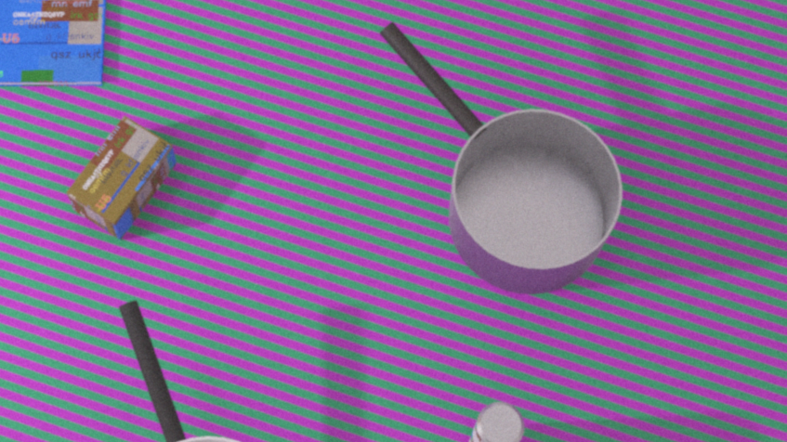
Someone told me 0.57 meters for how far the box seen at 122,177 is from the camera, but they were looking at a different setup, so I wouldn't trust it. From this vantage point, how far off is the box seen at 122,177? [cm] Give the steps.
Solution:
True size: about 12.9 cm
Endpoints: (90, 220), (153, 134)
Size in the image = sqrt((153 - 90)^2 + (220 - 134)^2) = 107 px
Focal length: about 1760 px
Distance = focal length * true size / size in the image = 1760 * 12.9 / 107 = 212.2 cm
